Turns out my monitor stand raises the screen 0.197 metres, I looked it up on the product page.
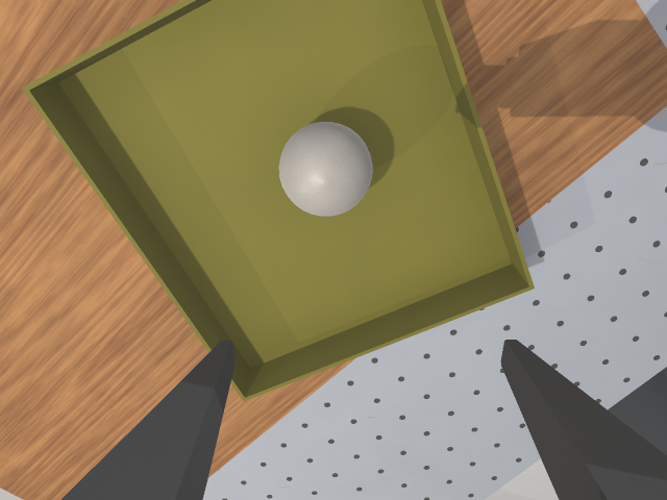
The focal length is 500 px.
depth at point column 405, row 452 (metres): 0.45
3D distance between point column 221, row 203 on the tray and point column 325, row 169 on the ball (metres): 0.098
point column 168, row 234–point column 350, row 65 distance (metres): 0.169
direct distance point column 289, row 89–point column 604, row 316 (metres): 0.298
